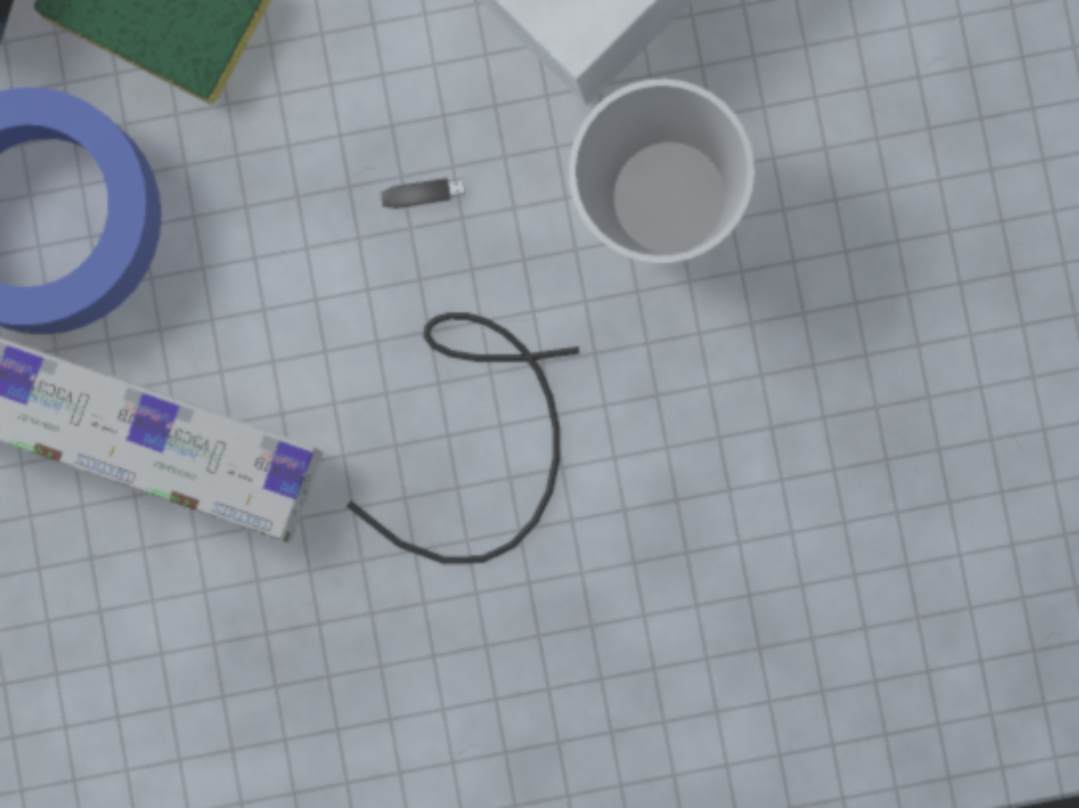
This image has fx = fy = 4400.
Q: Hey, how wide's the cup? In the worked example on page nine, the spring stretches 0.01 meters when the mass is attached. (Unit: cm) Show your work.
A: Distance ≈ 201.9 cm
Edge pixels: (570, 171), (753, 171)
Size in the image = 753 - 570 = 183 px
Actual size = distance × size in the image / focal length = 201.9 × 183 / 4400 = 8.4 cm
